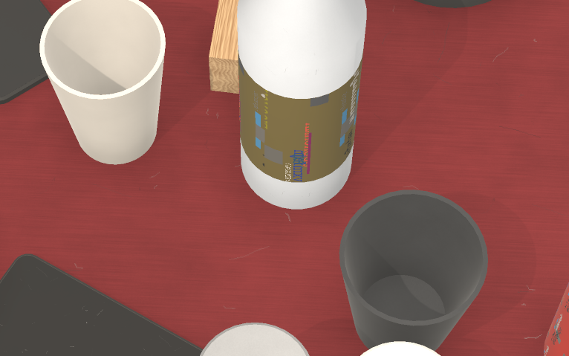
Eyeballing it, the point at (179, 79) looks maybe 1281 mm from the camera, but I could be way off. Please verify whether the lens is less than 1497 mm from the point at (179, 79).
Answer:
Yes.
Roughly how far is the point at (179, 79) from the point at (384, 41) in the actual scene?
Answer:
The Euclidean distance from the point at (179, 79) to the point at (384, 41) measures 149 mm.
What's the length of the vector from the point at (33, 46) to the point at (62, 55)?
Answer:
The straight-line distance between the point at (33, 46) and the point at (62, 55) is 89 mm.
